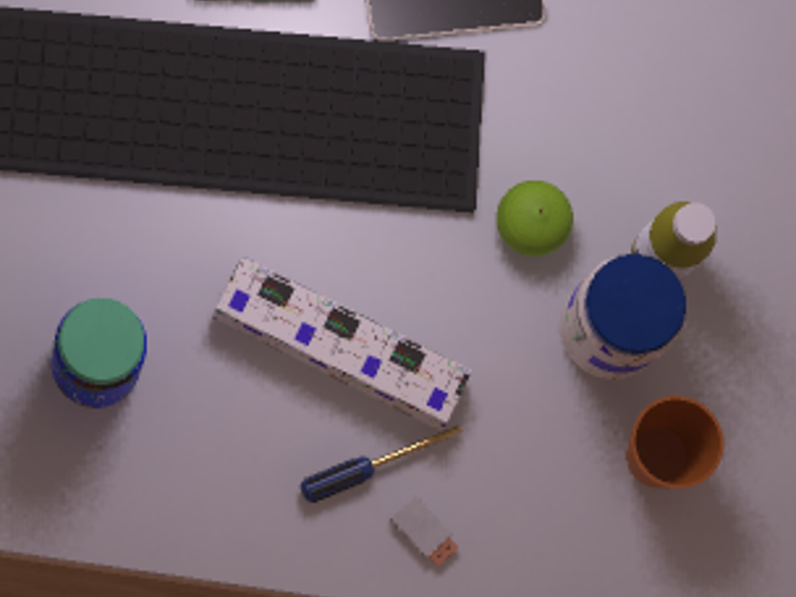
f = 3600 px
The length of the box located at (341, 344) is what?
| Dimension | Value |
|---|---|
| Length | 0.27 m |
You said it's 0.27 m.
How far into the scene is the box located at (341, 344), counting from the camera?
Depth: 3.8 m.
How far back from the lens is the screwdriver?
Depth: 3.8 m.
